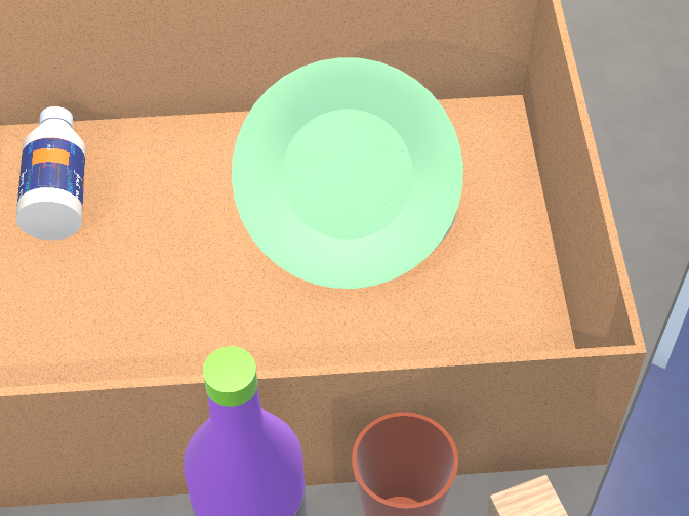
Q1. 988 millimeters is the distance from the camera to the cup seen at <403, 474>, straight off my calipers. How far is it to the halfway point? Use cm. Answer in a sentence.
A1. That would be 49.4 cm.

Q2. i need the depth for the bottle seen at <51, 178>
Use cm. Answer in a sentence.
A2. It's 112.8 cm away.

